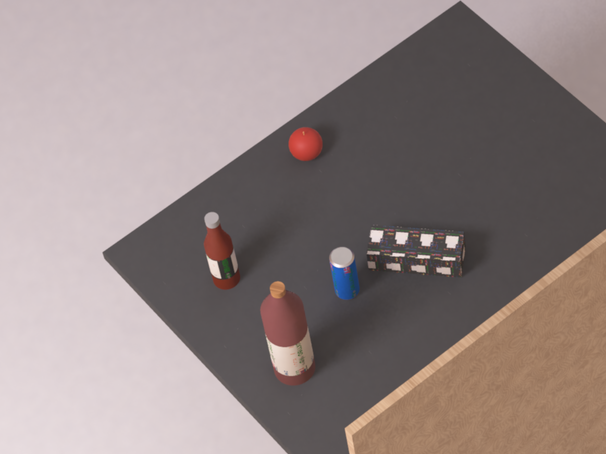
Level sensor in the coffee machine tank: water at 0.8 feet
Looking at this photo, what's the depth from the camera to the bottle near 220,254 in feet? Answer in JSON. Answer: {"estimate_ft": 15.1}
